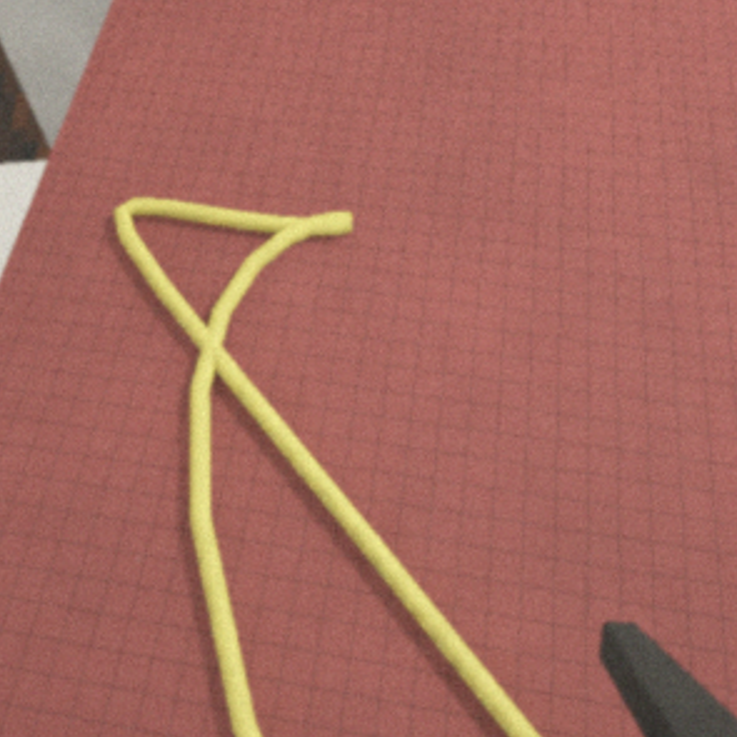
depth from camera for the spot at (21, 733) Approx. 22.2 cm.
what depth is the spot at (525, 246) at Approx. 29.7 cm.
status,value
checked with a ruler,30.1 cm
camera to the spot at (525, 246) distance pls 30.1 cm.
